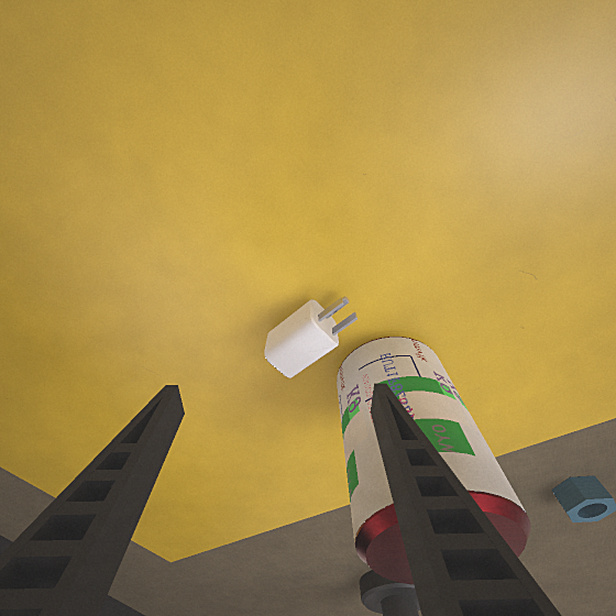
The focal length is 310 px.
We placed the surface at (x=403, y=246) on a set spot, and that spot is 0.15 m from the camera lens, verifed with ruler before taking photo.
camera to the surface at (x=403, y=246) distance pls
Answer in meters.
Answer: That's 0.15 m.
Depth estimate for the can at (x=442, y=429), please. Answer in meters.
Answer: Depth: 0.118 m.
